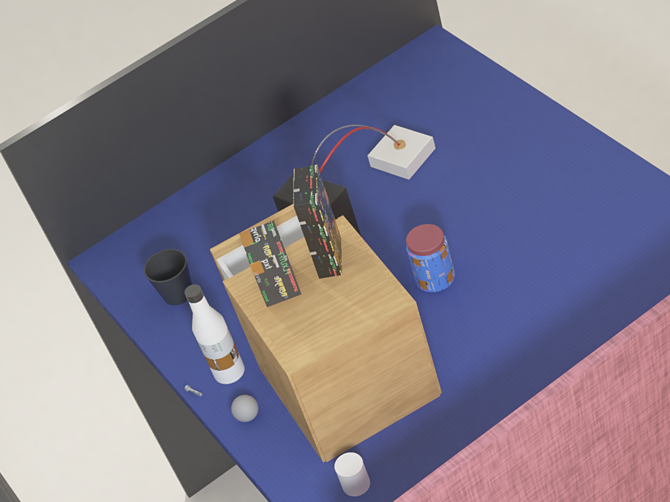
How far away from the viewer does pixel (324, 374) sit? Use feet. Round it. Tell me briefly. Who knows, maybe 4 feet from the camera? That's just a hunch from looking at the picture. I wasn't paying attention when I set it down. Estimated at 8 feet.
